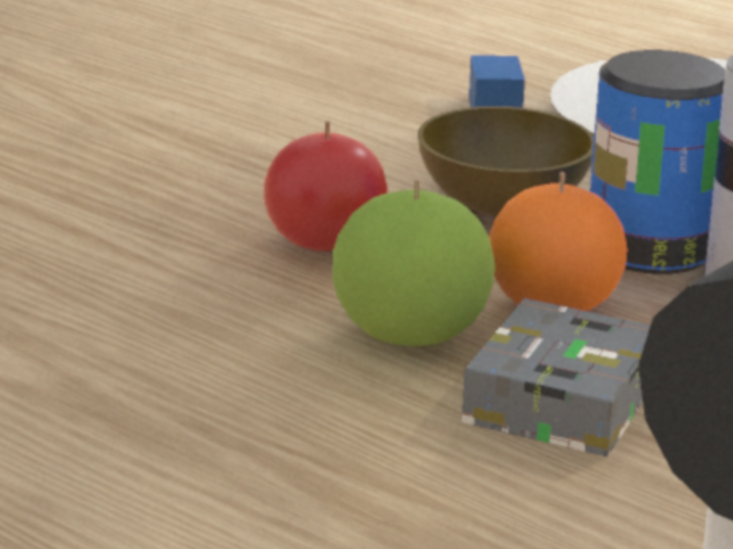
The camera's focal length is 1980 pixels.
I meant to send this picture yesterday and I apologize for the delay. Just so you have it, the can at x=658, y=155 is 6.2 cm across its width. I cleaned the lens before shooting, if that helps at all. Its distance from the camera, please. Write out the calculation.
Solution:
Actual size ≈ 6.2 cm (your figure)
Edges: (594, 155), (714, 167)
Size in the image = √((714 - 594)² + (167 - 155)²) = 121 px
Distance from the camera = focal length · actual size / size in the image = 1980 · 6.2 / 121 = 101.5 cm
